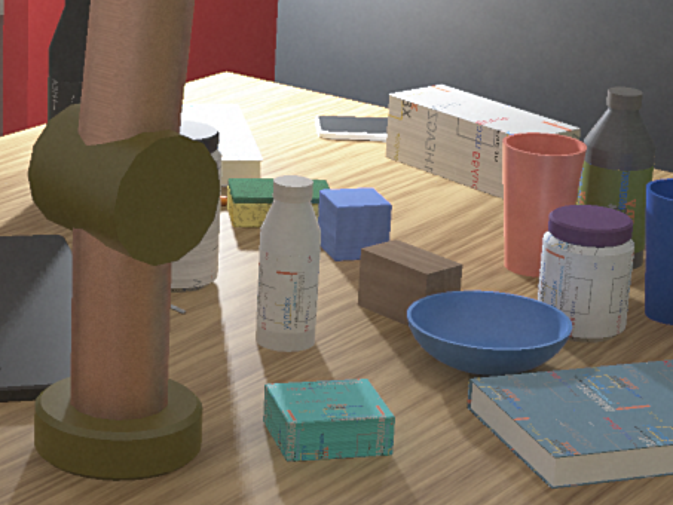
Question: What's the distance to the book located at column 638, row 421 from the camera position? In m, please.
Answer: 1.46 m

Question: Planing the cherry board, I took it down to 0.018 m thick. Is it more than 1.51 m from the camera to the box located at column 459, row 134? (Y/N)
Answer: Y

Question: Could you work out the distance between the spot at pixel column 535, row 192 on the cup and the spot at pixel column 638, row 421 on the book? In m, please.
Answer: 0.36 m

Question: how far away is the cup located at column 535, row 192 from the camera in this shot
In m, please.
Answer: 1.78 m

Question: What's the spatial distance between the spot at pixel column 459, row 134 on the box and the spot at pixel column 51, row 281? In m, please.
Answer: 0.51 m

